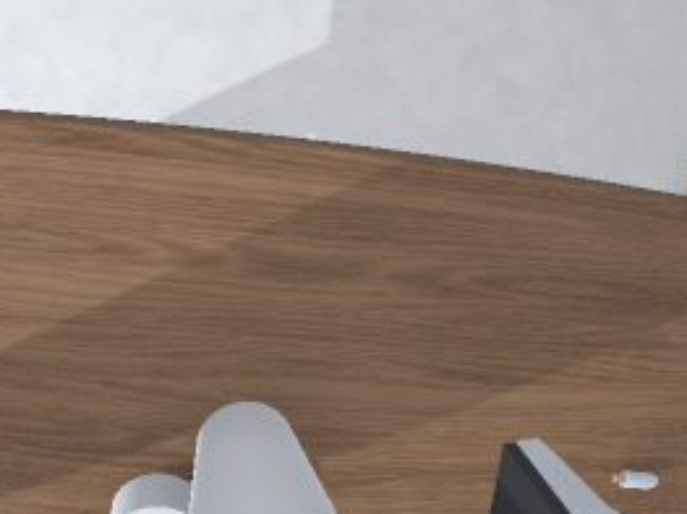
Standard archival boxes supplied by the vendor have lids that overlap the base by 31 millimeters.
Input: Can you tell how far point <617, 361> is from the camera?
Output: 396 millimeters
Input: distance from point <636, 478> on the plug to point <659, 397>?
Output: 54 millimeters
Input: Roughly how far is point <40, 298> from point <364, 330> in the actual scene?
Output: 159 millimeters
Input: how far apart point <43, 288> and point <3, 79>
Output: 870 millimeters
